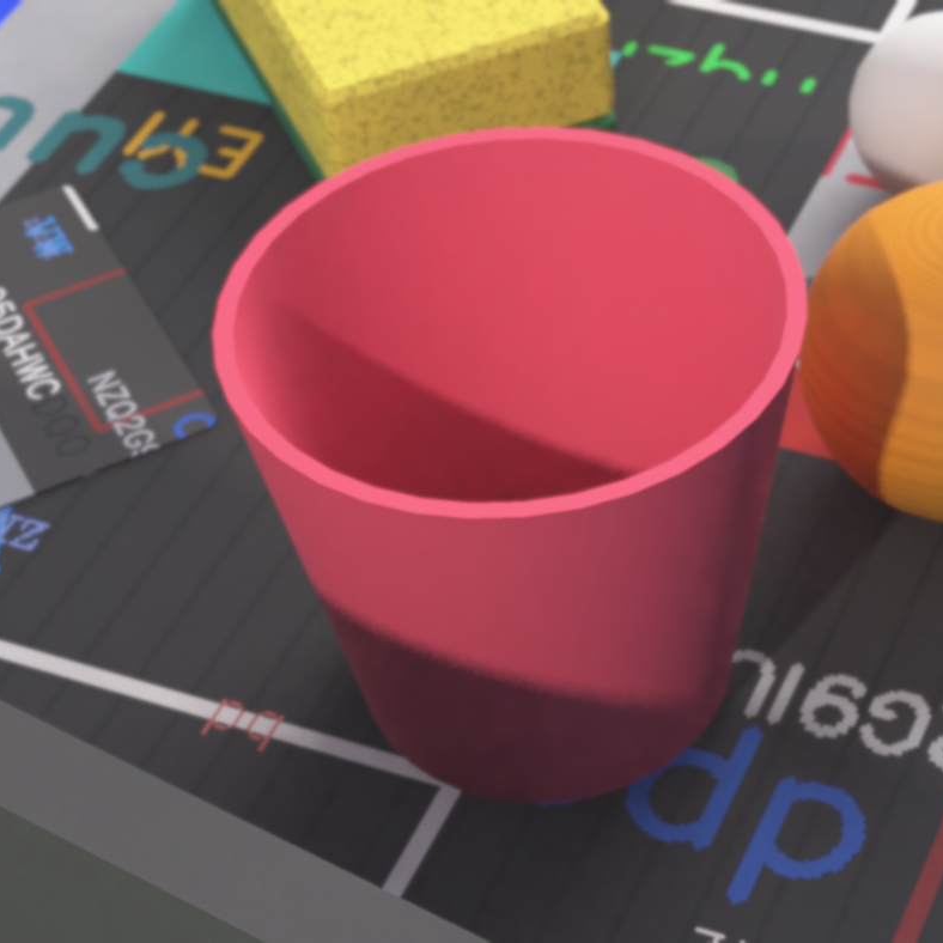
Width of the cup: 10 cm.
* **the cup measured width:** 10 cm
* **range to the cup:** 58 cm
